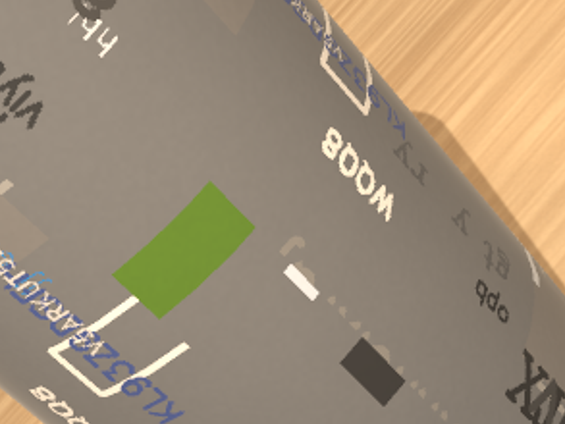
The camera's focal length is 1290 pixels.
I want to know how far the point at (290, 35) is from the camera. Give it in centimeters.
12.3 centimetres.

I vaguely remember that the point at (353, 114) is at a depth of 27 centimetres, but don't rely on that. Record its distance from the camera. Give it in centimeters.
12.7 centimetres.

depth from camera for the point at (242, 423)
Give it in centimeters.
12.6 centimetres.

